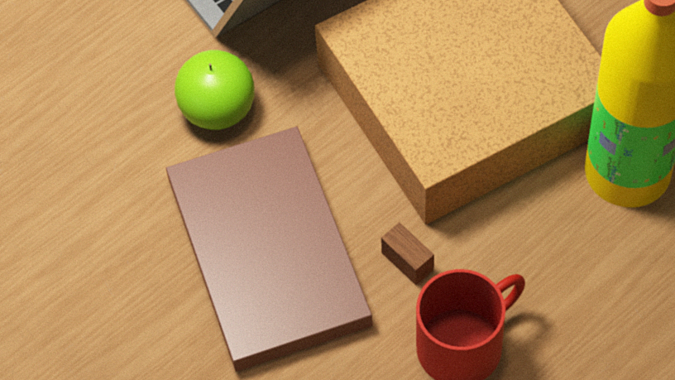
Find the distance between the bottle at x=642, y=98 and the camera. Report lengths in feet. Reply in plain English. It's about 5.5 feet away.
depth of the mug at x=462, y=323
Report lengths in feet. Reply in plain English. The mug at x=462, y=323 sits about 5.9 feet away.
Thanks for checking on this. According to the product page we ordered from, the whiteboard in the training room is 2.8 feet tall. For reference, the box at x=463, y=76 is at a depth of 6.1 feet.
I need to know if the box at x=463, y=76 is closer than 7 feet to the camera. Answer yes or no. yes
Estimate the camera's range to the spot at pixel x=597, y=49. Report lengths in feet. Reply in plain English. The depth is 6.4 feet.
